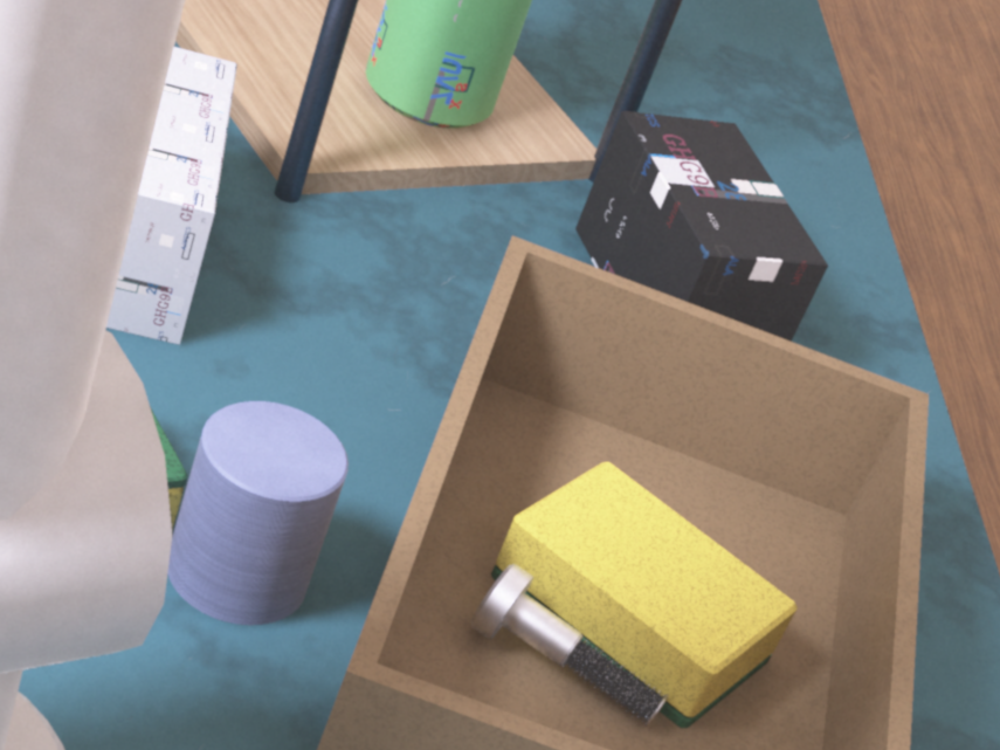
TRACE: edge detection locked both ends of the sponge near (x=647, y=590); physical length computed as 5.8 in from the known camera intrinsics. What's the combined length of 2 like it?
Going by the figure you gave, it's 11.6 in.
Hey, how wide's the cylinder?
Edge to edge, the cylinder spans 2.8 in.
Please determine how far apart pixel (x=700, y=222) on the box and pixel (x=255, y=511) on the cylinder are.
The straight-line distance between pixel (x=700, y=222) on the box and pixel (x=255, y=511) on the cylinder is 16.8 in.
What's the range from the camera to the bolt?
The camera depth at the bolt is 43.7 in.
